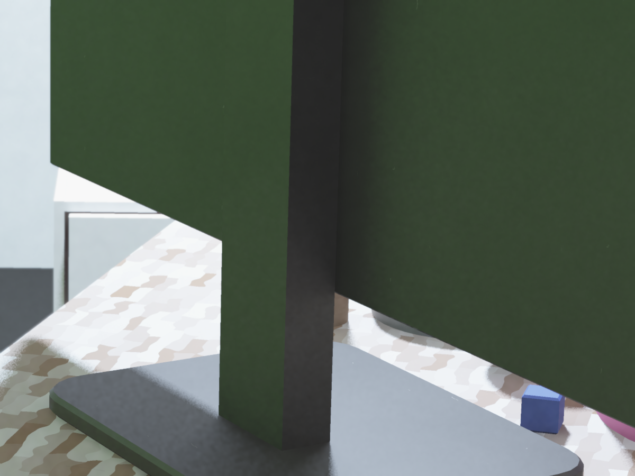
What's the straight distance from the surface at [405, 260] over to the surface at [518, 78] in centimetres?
11.4 cm.

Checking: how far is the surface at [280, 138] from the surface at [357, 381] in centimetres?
17.2 cm.

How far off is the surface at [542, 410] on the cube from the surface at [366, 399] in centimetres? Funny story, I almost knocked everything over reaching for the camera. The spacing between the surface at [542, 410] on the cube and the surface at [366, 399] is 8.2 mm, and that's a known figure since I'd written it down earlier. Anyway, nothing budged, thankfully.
8.2 mm can't be right. It looks like about 8.2 cm.

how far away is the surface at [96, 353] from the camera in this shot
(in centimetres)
122 cm.

